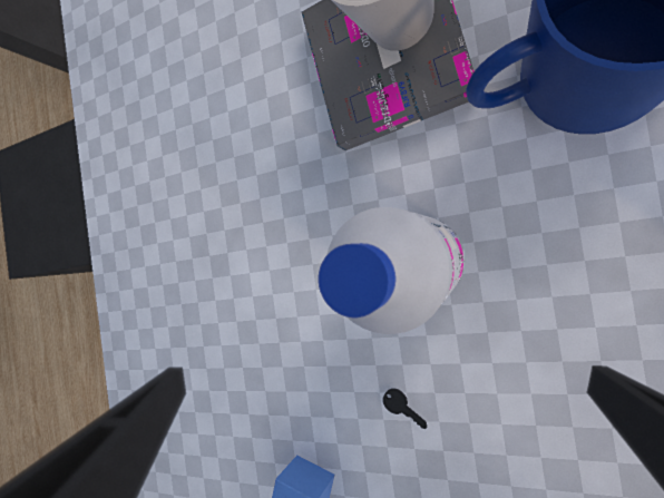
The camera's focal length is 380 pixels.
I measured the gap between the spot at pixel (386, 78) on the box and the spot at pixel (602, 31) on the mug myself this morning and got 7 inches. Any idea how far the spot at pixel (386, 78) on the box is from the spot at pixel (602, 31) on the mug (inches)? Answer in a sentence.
The distance from the spot at pixel (386, 78) on the box to the spot at pixel (602, 31) on the mug is 7 inches.
